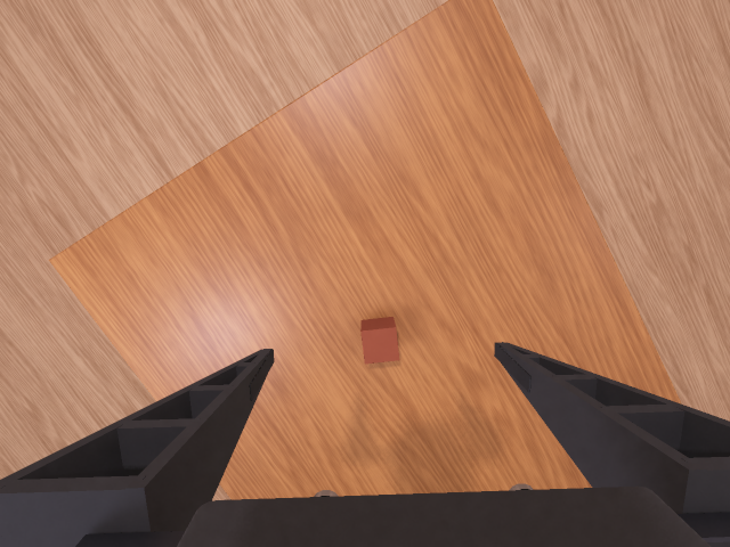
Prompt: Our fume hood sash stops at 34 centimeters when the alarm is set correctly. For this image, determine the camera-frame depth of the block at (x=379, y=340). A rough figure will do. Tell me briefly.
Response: 39 centimeters, roughly.

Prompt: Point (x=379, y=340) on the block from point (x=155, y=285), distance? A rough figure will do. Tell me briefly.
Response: I get 28 centimeters.

